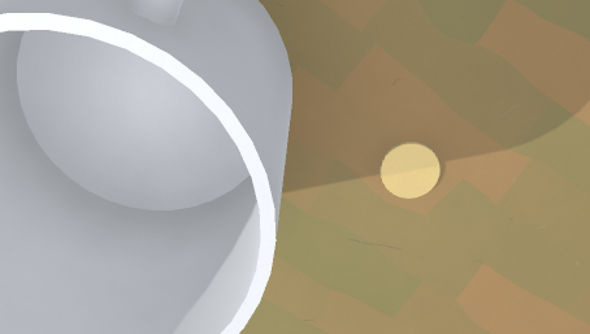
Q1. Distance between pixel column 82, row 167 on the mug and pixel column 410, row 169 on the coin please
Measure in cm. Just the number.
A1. 10.1

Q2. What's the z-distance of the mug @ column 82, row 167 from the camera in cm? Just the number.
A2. 25.1

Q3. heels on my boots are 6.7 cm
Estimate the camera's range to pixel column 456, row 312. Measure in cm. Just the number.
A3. 27.2

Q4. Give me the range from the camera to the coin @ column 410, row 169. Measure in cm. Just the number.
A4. 25

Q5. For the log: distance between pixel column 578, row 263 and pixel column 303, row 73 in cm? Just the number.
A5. 11.2

